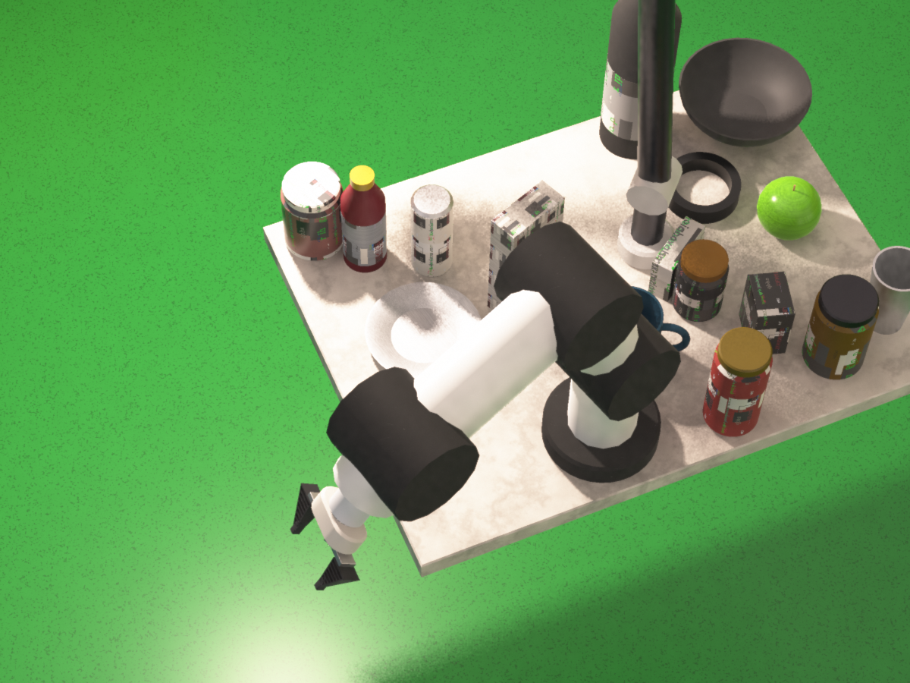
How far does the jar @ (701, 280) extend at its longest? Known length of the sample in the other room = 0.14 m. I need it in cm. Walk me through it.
Depth ≈ 264.3 cm
Edge pixels: (692, 320), (708, 240)
Span in pixels = √((708 − 692)² + (320 − 240)²) = 82 px
Focal length ≈ 2120 px
True span = depth × span in pixels / focal length = 264.3 × 82 / 2120 = 10.2 cm
